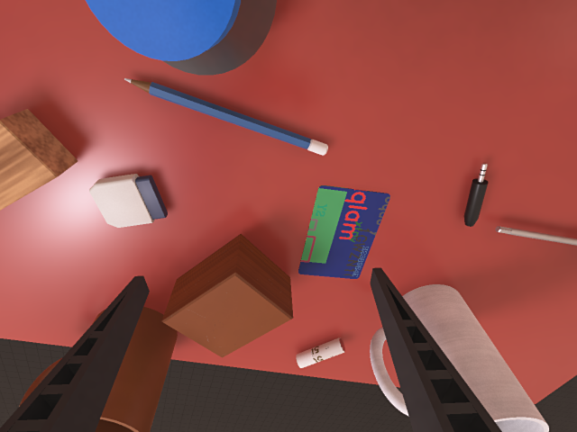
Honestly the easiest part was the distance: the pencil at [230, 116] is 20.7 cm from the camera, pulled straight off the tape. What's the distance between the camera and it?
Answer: 20.7 cm
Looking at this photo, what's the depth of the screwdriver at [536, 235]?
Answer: 27.1 cm
